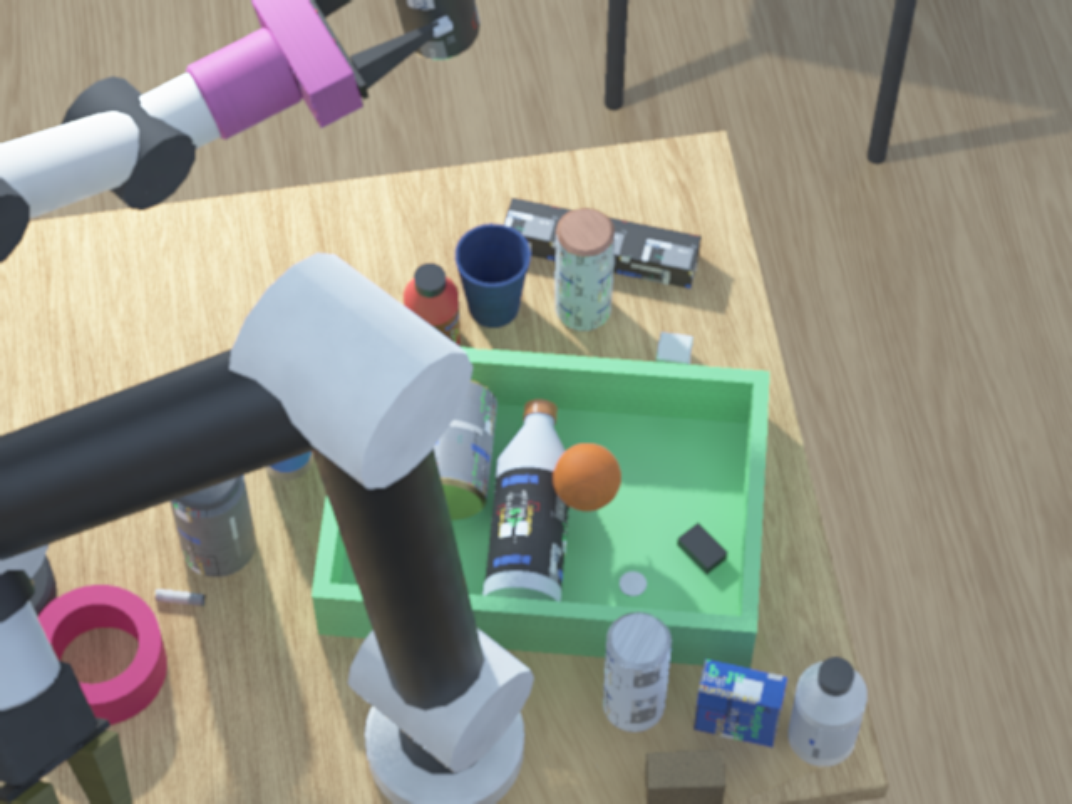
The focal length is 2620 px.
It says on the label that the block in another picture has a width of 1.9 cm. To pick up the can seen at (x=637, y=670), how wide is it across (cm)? Looks like 5 cm.
